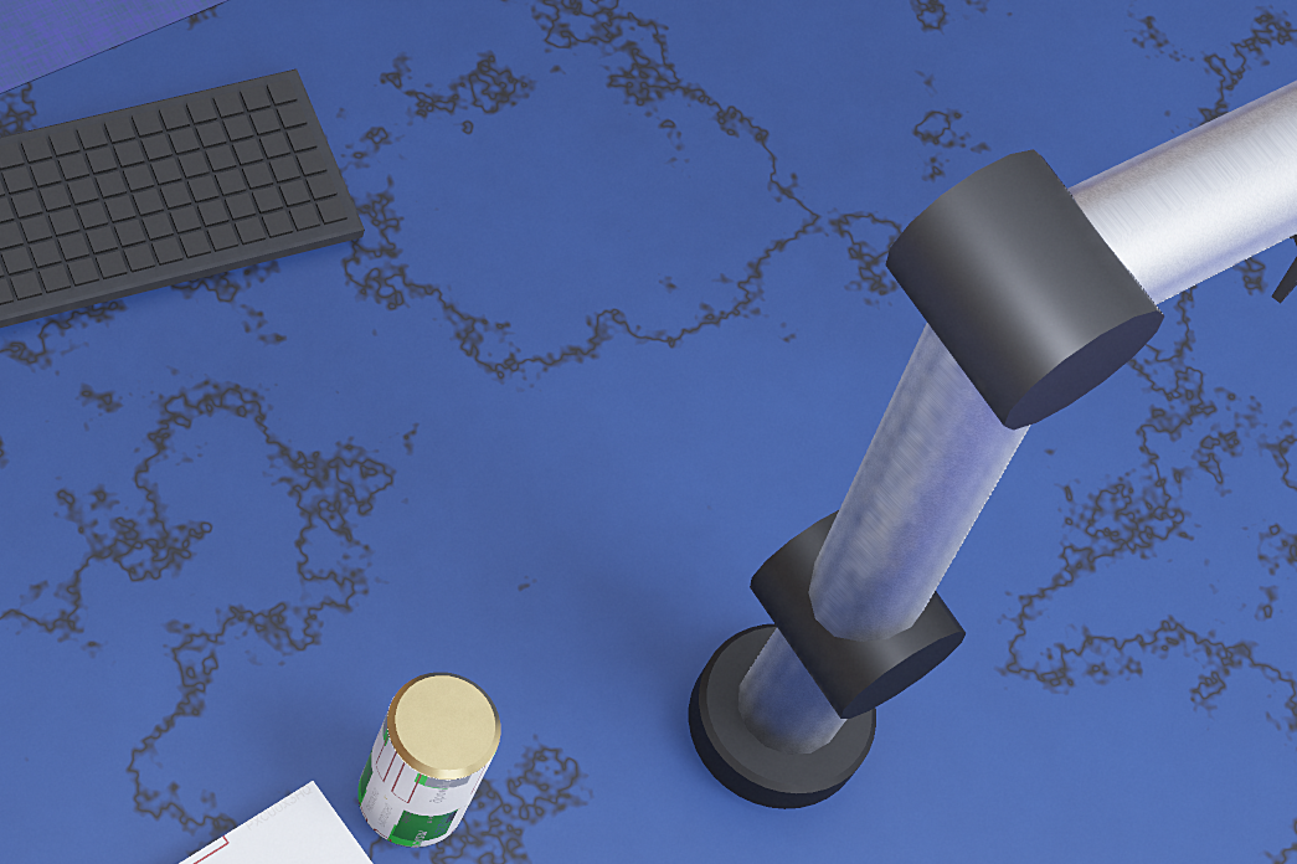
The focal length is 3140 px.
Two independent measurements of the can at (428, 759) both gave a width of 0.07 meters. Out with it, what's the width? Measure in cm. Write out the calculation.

Physical size: about 7.0 cm (given)
Answer: 7.0 cm
